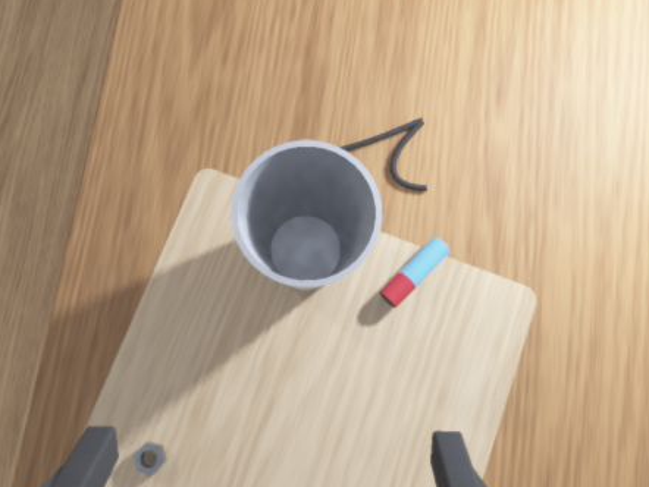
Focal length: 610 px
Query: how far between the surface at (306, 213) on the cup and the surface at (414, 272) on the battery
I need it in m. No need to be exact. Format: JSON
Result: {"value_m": 0.08}
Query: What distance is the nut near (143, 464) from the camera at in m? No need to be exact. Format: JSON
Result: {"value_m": 0.36}
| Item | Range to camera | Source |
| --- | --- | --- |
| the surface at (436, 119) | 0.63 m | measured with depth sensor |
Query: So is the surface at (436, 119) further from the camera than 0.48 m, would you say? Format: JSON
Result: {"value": true}
